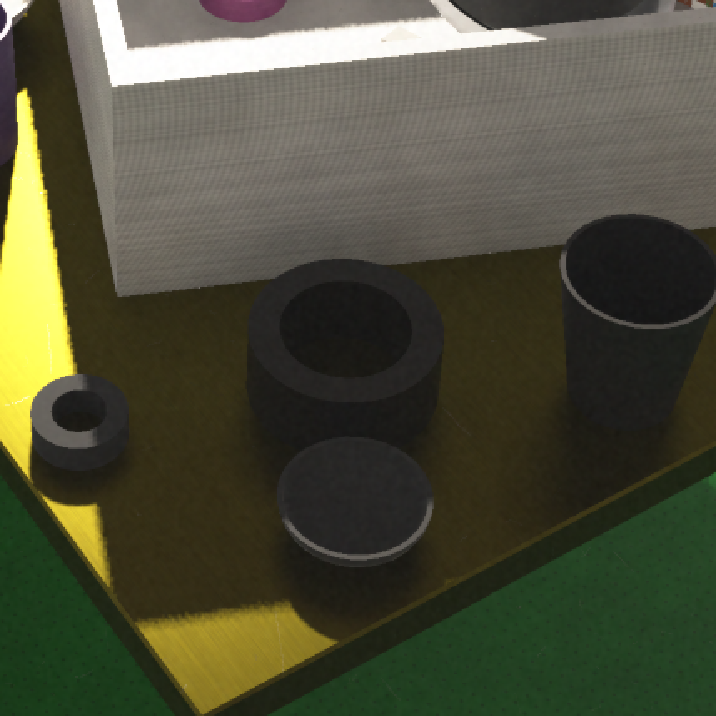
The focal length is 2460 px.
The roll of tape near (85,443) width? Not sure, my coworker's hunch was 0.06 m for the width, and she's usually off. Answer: 0.05 m
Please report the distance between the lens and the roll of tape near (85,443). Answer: 1.38 m
